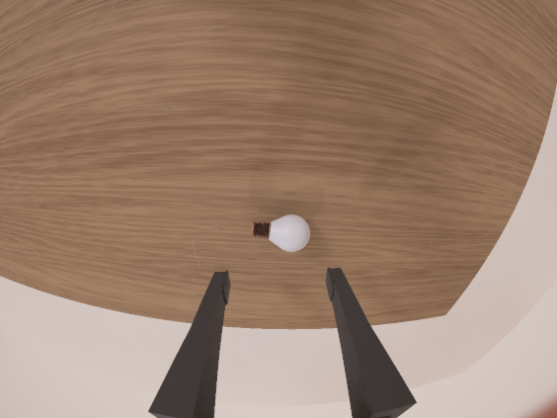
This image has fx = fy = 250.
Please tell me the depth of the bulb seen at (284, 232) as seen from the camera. The bulb seen at (284, 232) has a depth from the camera of 15.9 centimetres.
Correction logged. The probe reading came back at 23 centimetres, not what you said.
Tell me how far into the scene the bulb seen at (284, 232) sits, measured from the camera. The camera is separated from the bulb seen at (284, 232) by 23 centimetres.
